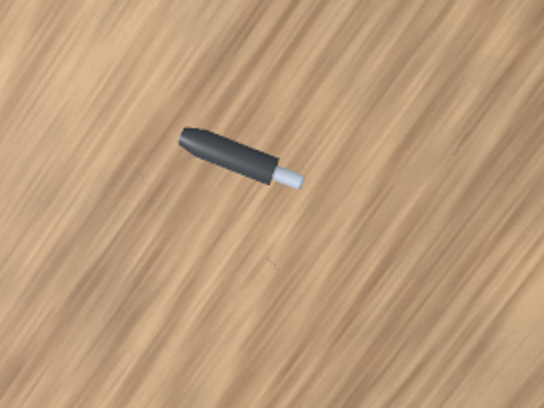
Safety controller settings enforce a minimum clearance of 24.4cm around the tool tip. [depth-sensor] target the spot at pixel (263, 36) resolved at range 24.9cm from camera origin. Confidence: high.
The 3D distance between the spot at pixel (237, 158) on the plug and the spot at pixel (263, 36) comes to 4.5cm.
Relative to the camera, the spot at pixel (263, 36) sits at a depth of 24.9cm.
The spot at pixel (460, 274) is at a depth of 25.4cm.
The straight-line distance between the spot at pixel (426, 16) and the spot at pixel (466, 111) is 3.6cm.
